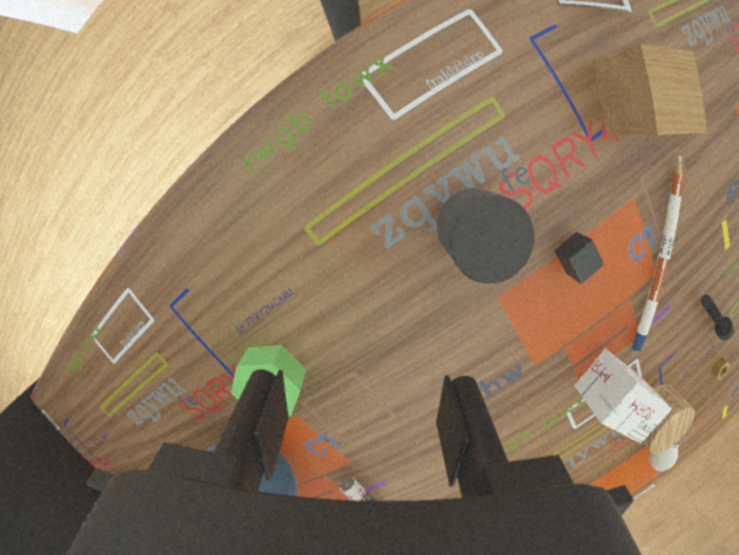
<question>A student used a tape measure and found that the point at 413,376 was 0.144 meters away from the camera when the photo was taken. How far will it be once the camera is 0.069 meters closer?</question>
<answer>0.075 meters</answer>
